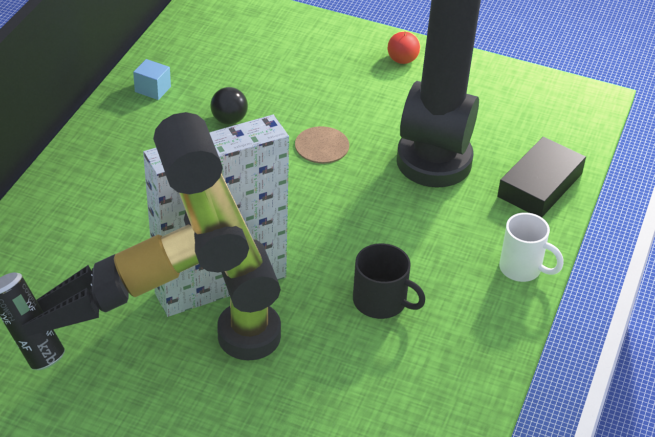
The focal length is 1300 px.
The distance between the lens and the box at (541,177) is 220 cm.
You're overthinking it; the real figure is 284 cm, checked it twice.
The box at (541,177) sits 284 cm from the camera.
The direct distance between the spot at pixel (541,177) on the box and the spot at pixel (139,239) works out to 88 cm.
